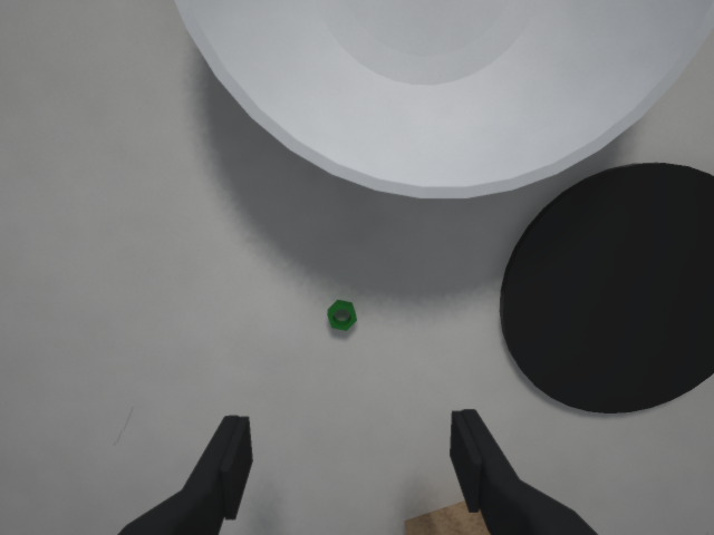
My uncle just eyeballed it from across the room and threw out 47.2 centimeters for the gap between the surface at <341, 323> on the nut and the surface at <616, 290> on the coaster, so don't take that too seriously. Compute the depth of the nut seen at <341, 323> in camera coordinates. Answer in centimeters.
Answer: 16.4
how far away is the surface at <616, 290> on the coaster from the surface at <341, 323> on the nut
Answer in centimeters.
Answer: 10.1
